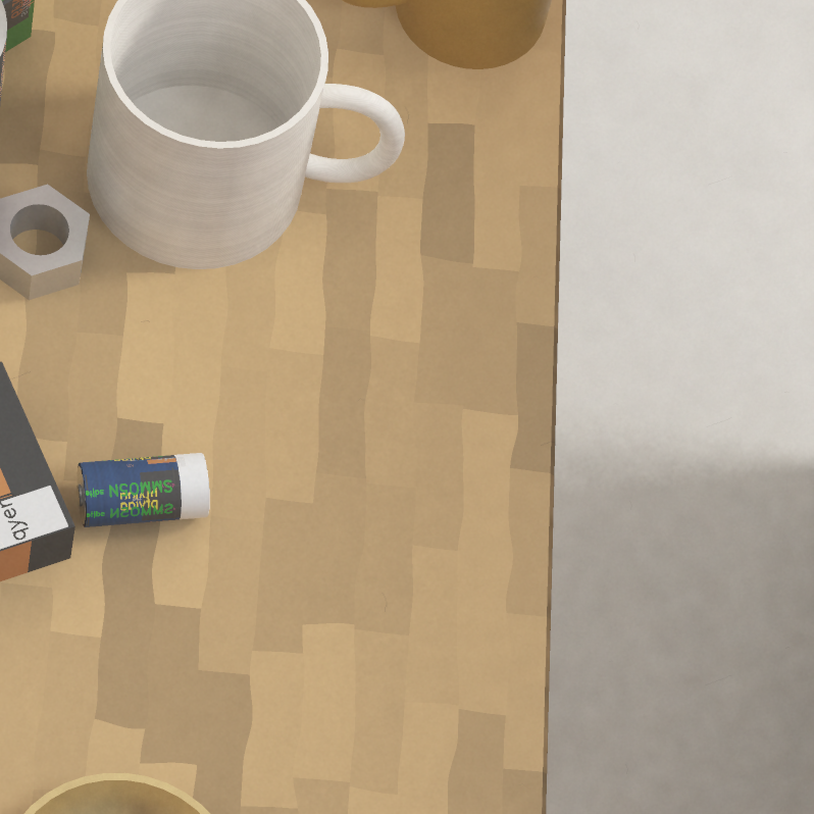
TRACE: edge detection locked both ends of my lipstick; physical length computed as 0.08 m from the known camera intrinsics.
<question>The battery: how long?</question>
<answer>~0.05 m.</answer>
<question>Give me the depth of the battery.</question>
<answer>~1.7 m.</answer>
